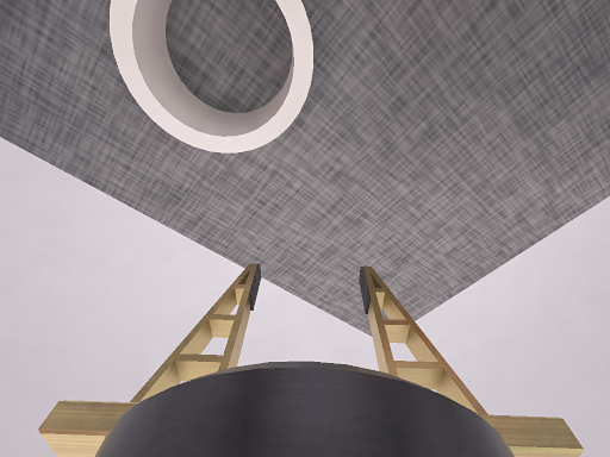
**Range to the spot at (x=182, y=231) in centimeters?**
26.5

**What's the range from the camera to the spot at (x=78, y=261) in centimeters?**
115.6

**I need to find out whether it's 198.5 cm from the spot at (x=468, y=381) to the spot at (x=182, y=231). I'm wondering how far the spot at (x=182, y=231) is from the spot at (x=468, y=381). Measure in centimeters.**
210.8

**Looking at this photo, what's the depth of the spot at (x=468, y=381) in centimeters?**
183

